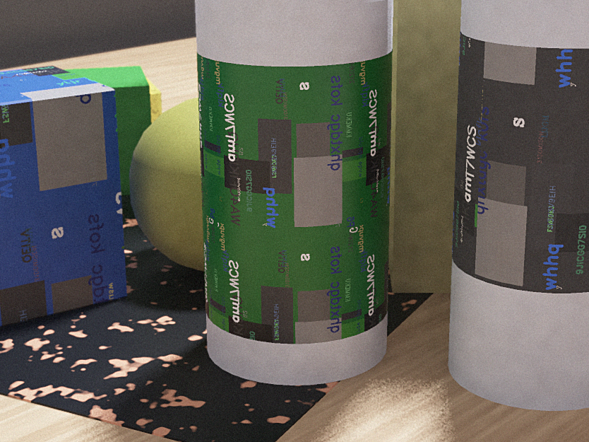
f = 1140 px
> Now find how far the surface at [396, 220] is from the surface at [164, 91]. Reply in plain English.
Between the surface at [164, 91] and the surface at [396, 220], the distance is 42.4 centimeters.
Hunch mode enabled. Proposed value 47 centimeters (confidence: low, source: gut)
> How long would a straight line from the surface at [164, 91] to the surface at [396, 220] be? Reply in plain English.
The 3D distance between the surface at [164, 91] and the surface at [396, 220] comes to 42.4 centimeters.
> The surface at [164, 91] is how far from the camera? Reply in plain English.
The distance between the lens and the surface at [164, 91] is 83.7 centimeters.
